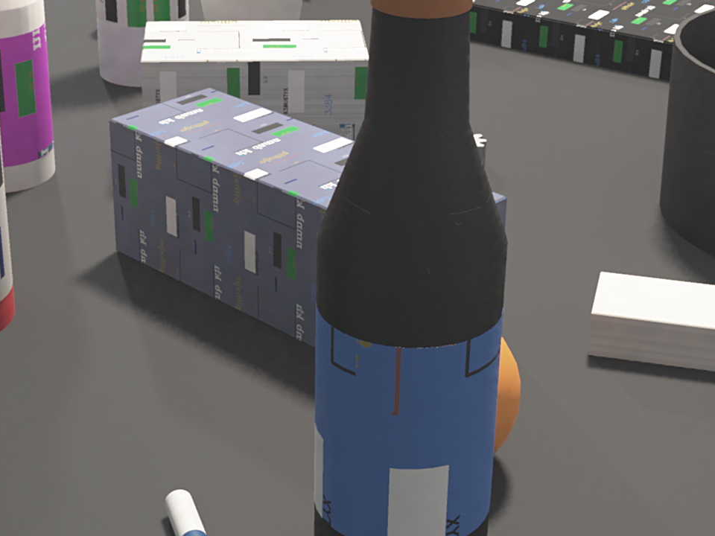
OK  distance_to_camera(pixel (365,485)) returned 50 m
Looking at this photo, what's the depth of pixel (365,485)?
About 50.3 centimetres, going by the photo. Is 50 m a typo?
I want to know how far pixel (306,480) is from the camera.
~61.6 centimetres
